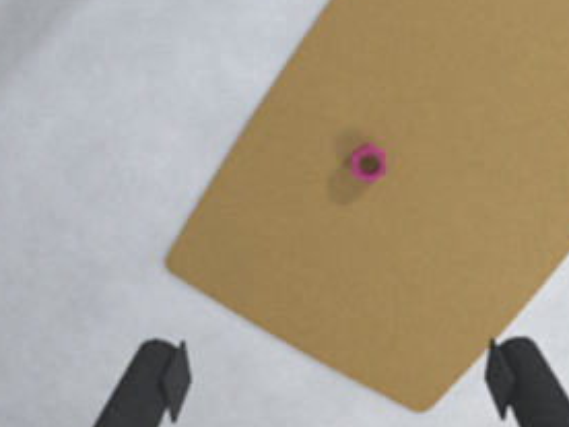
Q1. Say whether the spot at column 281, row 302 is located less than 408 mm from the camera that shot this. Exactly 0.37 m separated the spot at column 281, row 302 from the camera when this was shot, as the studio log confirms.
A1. Yes

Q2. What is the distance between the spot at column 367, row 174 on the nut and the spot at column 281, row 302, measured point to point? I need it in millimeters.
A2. 116 mm

